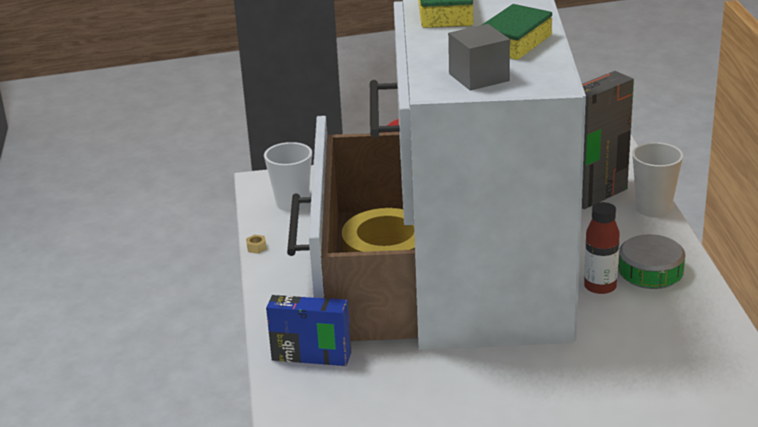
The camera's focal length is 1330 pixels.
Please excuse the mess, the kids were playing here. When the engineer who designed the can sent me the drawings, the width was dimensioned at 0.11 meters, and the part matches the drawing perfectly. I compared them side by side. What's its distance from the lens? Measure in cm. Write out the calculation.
Real size: about 11.0 cm, as given
Endpoints: (619, 259), (684, 263)
Size in the image = sqrt((684 - 619)^2 + (263 - 259)^2) = 65 px
Depth = focal length * real size / size in the image = 1330 * 11.0 / 65 = 225.1 cm
